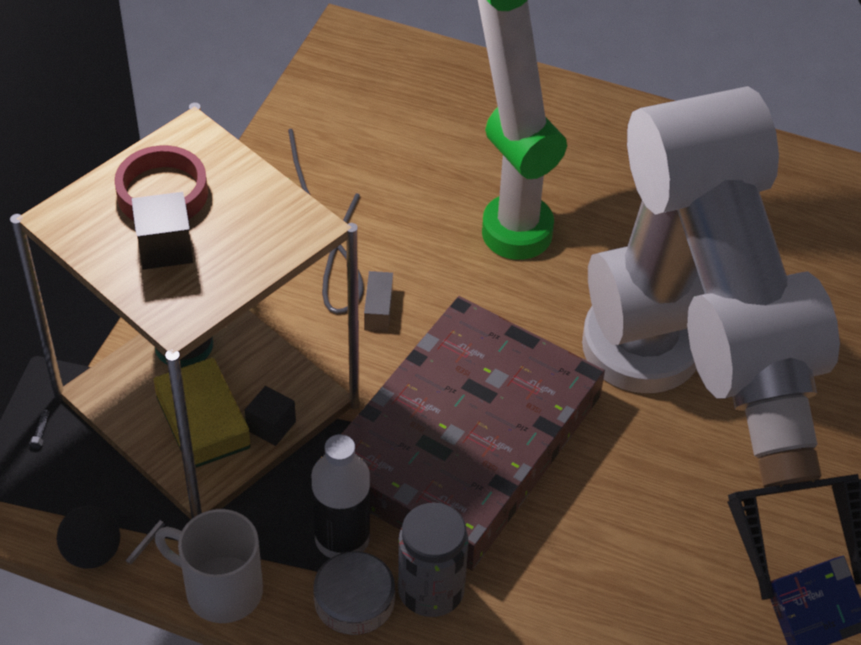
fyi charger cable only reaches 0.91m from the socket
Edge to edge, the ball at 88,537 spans 0.07m.
